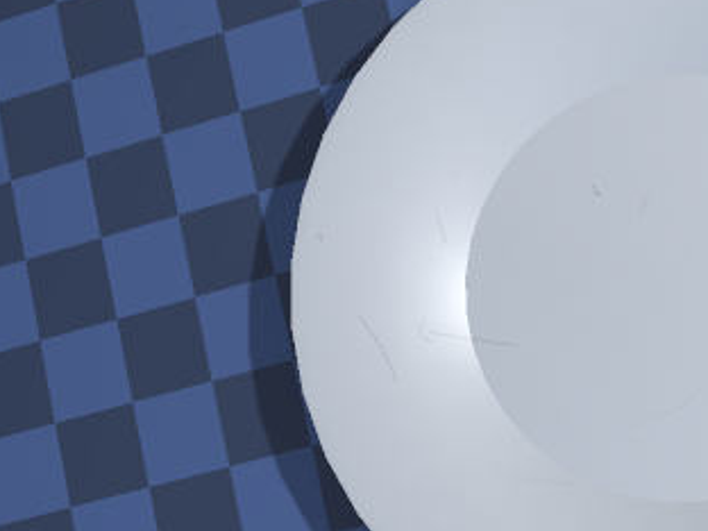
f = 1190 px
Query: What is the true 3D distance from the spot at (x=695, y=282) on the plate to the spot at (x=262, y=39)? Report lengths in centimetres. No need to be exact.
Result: 12
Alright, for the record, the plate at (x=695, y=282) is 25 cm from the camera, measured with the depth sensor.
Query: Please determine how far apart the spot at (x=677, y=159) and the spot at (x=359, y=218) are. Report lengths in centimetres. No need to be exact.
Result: 7
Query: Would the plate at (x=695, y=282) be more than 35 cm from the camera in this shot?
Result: no
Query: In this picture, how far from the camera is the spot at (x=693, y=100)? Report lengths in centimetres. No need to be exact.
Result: 26
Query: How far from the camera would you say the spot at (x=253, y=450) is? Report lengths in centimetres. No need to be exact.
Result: 28
